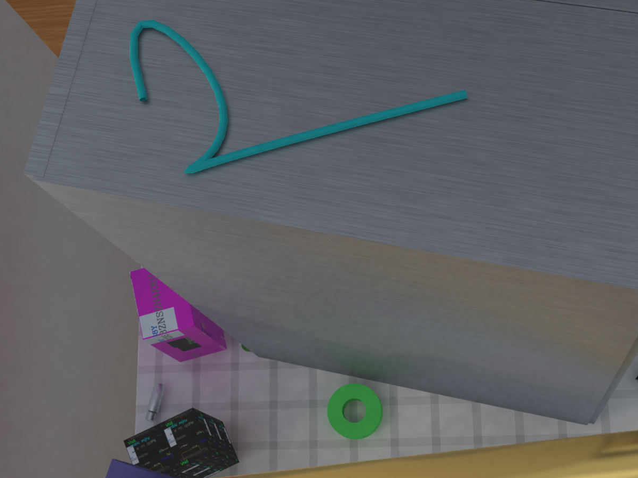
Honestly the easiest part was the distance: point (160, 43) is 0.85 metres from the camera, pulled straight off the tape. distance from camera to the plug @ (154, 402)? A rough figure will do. Approx. 1.57 metres
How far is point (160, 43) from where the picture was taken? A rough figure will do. 0.85 metres
